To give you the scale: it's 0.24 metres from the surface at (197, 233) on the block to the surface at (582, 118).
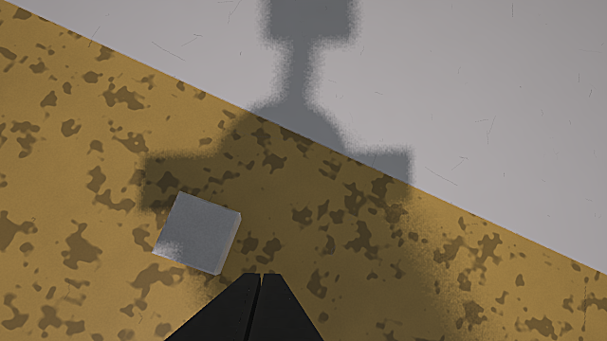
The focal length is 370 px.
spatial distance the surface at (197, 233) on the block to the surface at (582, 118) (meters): 0.24
